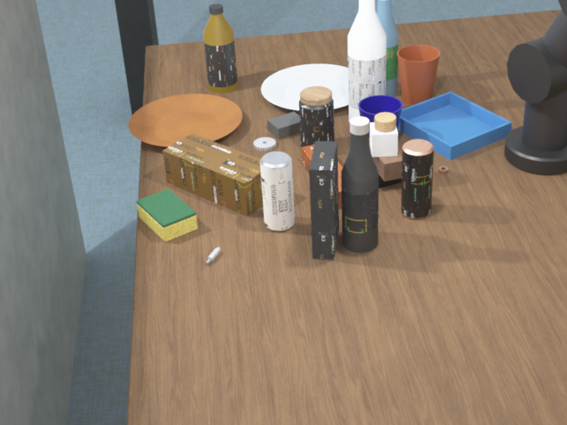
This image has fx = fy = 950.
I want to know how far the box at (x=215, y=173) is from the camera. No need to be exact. 1.7 m
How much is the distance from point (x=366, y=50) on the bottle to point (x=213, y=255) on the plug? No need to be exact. 0.5 m
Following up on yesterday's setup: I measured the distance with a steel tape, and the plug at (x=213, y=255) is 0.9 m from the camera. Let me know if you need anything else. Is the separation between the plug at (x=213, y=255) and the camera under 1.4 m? Yes
